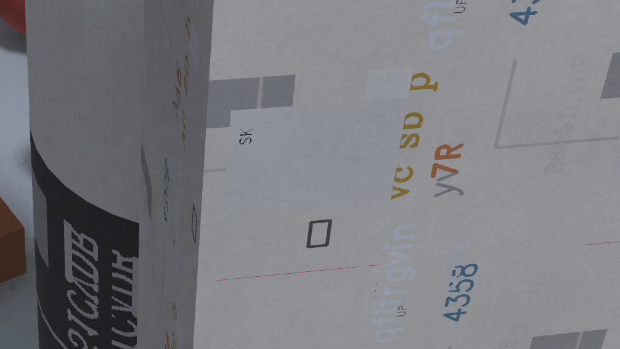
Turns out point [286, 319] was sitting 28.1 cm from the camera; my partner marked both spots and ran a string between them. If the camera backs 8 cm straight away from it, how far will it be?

36.1 cm

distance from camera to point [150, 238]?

33.5 cm

